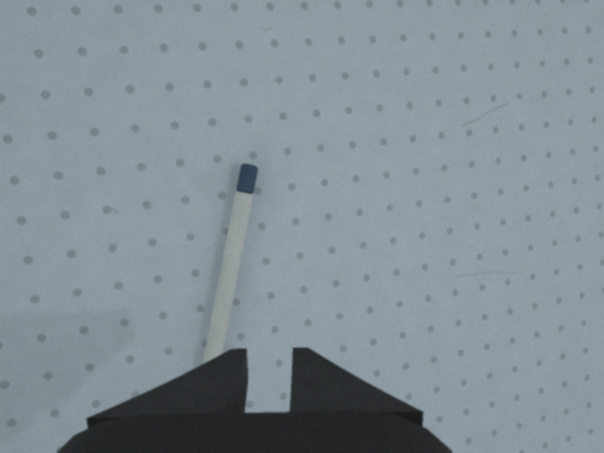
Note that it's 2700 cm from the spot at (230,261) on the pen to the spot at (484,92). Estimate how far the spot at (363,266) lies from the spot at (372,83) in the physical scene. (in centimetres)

8.7 cm.

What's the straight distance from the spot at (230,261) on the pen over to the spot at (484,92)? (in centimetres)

About 15.5 cm, going by the photo. Is 2700 cm a typo?

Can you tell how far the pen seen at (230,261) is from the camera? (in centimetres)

22.5 cm.

